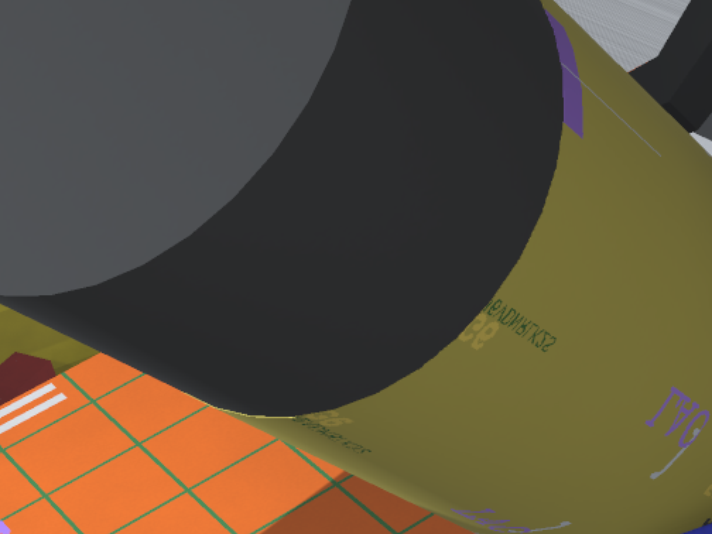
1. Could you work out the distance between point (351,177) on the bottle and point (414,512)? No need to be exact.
Approx. 27 cm
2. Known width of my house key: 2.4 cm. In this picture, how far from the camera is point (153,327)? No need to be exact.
Approx. 19 cm
